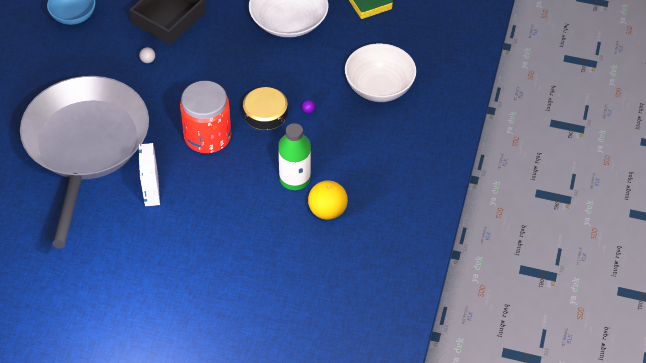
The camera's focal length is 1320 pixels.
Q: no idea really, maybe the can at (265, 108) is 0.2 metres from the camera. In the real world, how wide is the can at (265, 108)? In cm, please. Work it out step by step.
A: Distance ≈ 251.7 cm
Opposite edges: (243, 108), (287, 108)
Span in the image = 287 - 243 = 44 px
Actual span = distance * span in the image / focal length = 251.7 * 44 / 1320 = 8.4 cm
